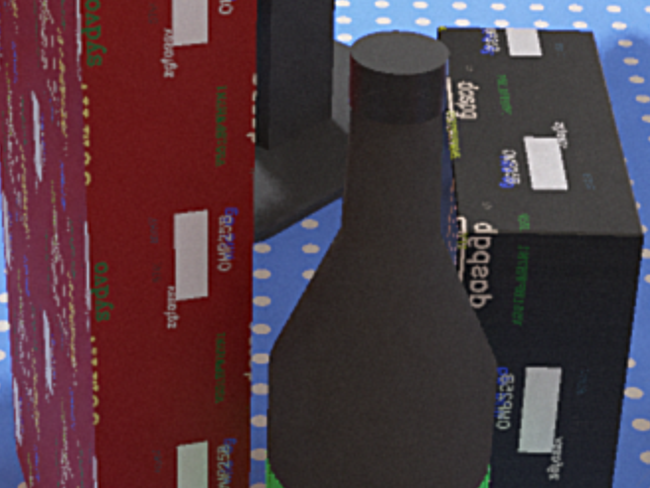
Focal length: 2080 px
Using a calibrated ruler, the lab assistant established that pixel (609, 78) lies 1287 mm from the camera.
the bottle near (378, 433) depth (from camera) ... 657 mm
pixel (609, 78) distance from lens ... 1287 mm
